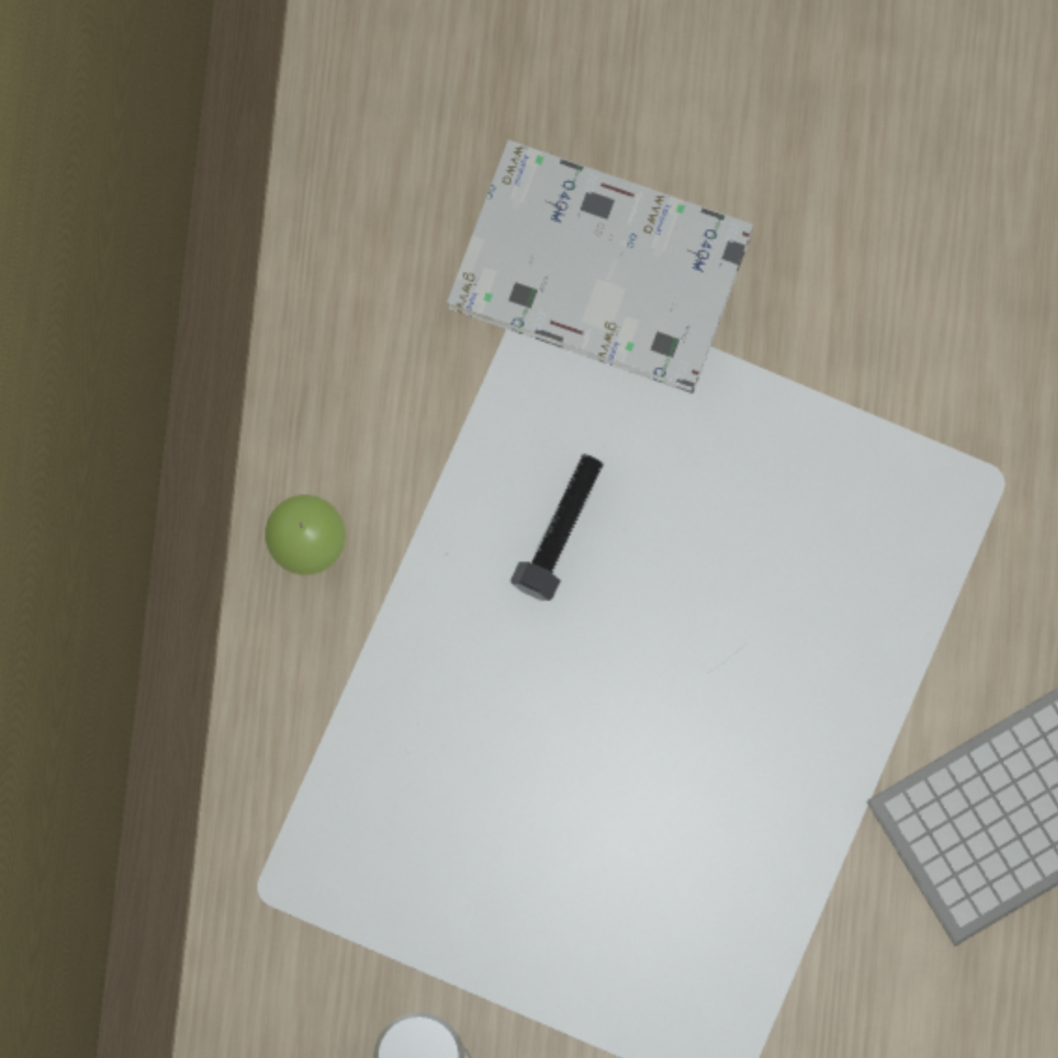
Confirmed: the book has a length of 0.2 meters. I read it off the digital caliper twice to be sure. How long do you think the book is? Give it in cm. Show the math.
Actual size = 20.0 cm (your figure)
So the length is 20.0 cm.
